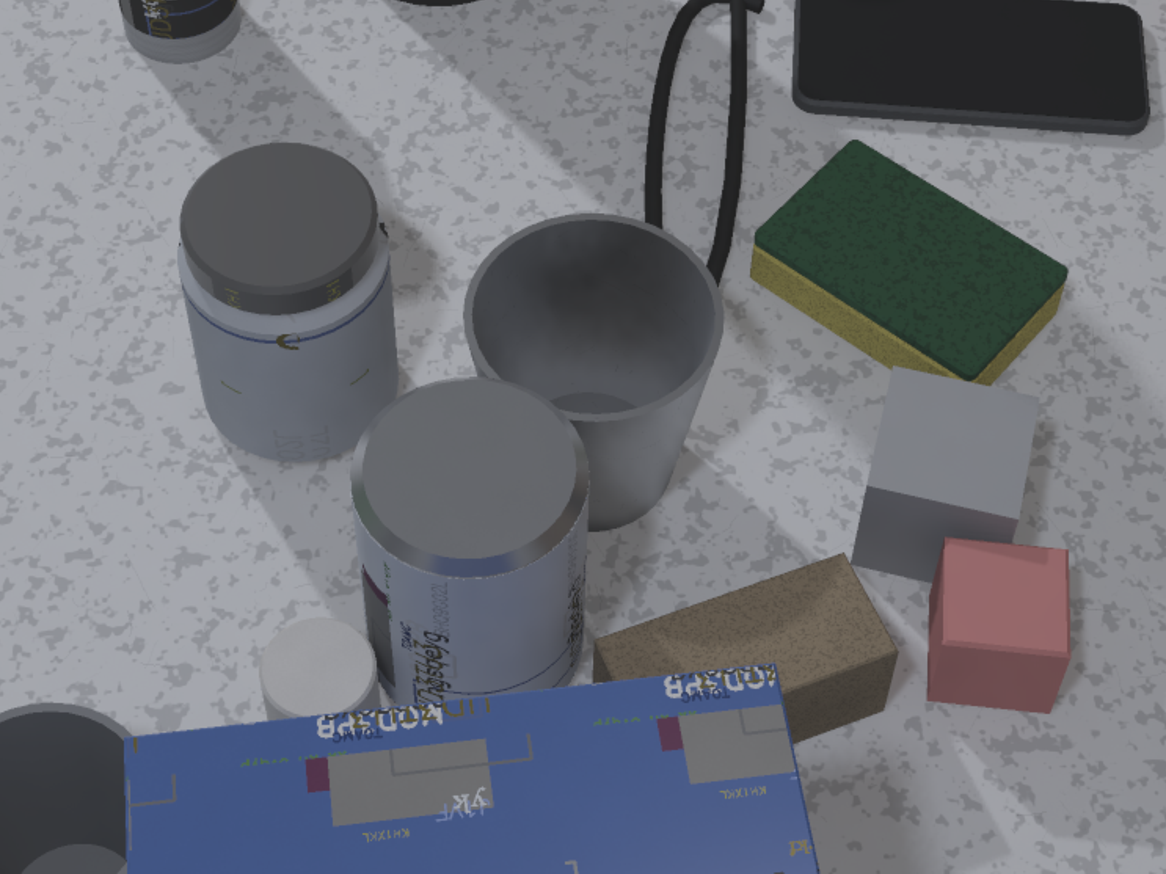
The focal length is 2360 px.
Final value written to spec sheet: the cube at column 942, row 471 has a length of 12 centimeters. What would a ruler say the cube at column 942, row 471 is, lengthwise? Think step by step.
Real span ~ 12.0 cm (from the question)
No estimate is needed, so the answer is 12.0 cm.
